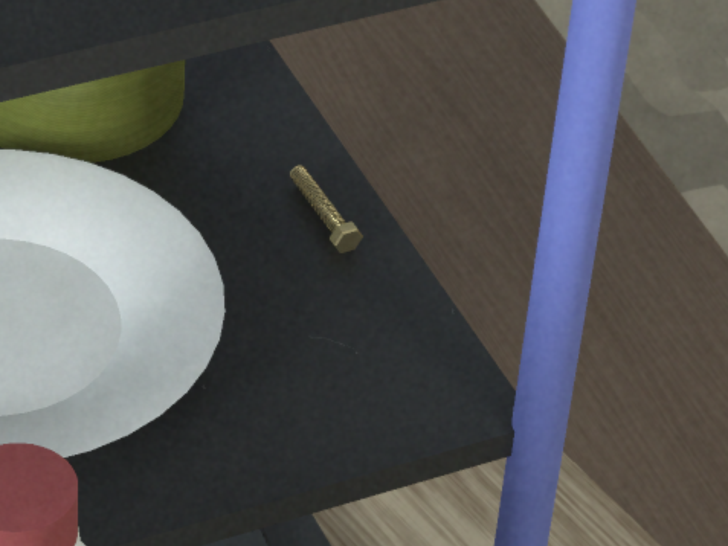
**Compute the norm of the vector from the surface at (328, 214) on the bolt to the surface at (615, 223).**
~0.344 m

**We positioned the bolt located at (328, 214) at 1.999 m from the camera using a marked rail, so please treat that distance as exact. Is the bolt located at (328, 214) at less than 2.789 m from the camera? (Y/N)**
Y

